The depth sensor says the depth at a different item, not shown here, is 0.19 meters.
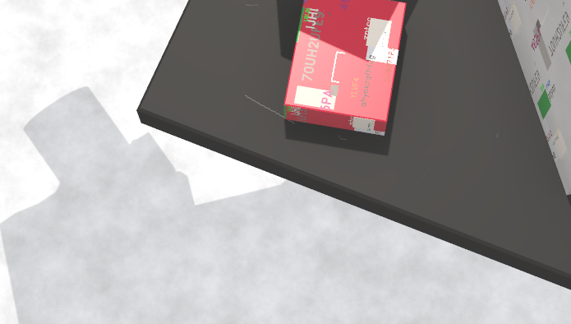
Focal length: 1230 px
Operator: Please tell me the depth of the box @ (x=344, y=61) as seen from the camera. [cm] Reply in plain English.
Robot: Roughly 77.7 centimetres.
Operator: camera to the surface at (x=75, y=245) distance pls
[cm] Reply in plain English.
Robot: It's 172 centimetres away.
